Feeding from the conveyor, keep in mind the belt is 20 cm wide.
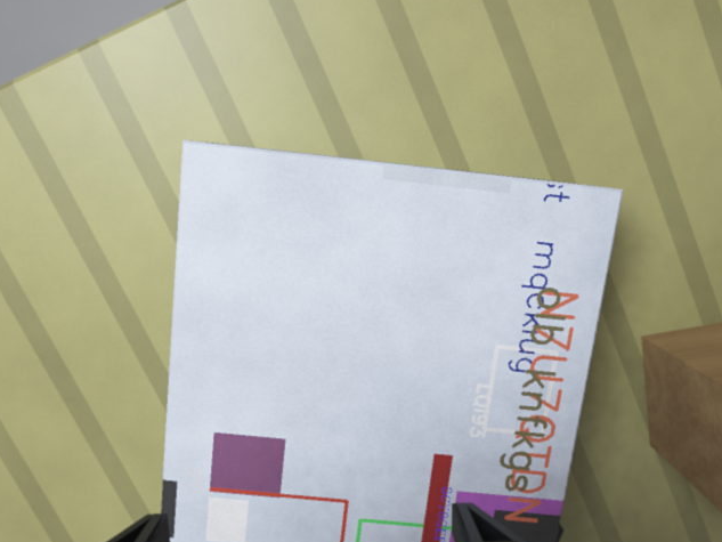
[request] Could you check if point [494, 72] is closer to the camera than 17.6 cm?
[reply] no
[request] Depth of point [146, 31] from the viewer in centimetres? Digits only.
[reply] 23.6
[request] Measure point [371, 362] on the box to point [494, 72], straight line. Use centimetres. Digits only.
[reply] 12.2
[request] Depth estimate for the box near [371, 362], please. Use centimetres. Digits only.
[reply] 21.1
